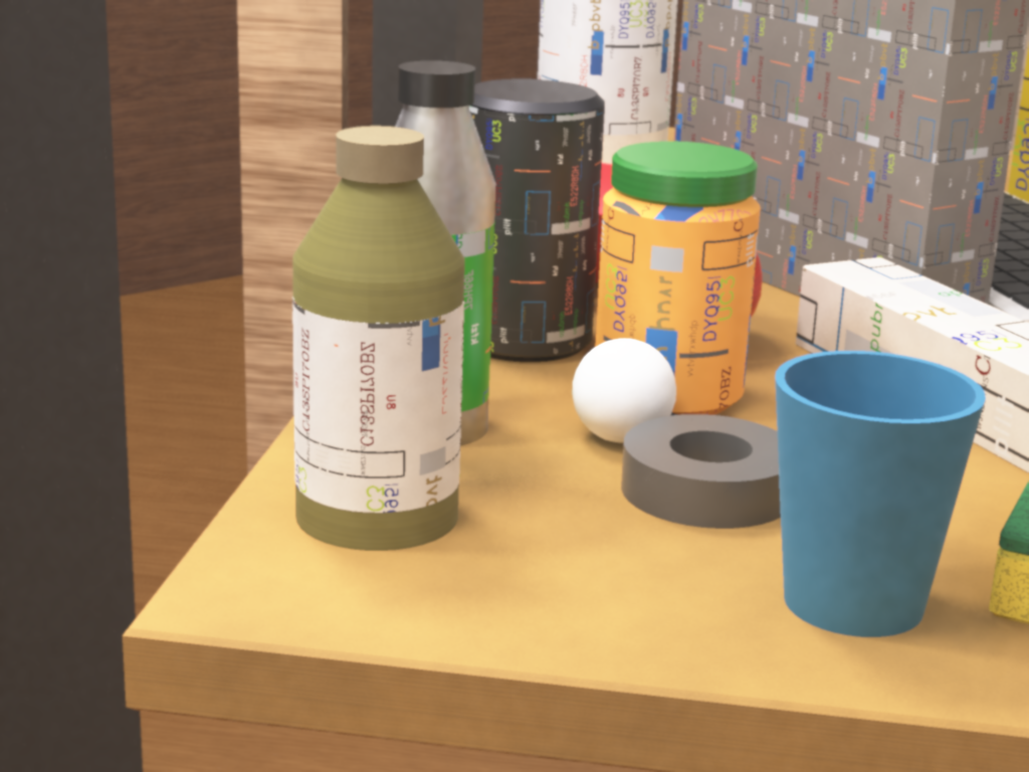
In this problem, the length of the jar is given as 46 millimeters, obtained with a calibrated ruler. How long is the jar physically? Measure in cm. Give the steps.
Real size ≈ 4.6 cm, as given
No estimate is needed, so the answer is 4.6 cm.
